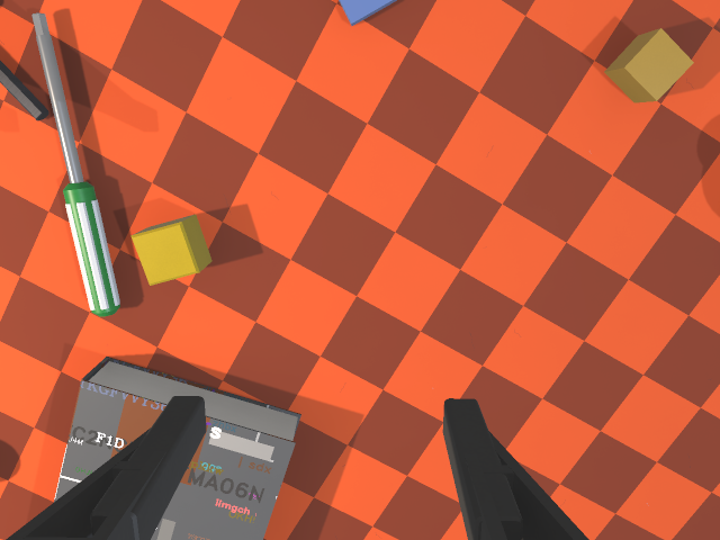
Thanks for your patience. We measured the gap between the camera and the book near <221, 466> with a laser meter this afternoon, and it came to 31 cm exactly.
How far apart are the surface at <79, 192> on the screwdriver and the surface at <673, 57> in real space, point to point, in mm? ~298 millimetres
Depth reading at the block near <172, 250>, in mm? ~284 millimetres
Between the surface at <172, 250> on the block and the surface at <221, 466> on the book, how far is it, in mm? ~122 millimetres
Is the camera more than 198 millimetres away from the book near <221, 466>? yes
